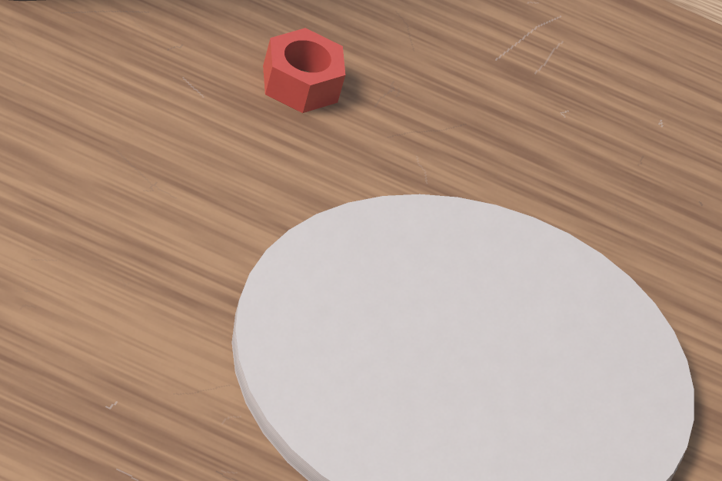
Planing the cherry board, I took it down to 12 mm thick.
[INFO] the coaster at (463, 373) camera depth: 760 mm
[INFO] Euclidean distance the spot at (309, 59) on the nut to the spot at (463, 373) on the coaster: 95 mm
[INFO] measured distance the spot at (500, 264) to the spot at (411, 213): 22 mm
